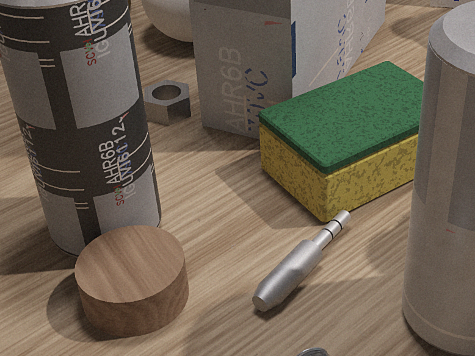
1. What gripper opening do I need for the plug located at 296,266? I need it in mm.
Around 12 millimetres.
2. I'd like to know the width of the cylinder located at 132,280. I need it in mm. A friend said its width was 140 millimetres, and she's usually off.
Around 44 millimetres.
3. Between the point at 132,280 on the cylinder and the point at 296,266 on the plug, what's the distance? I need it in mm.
Around 70 millimetres.
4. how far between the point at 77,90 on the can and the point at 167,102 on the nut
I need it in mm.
Around 141 millimetres.
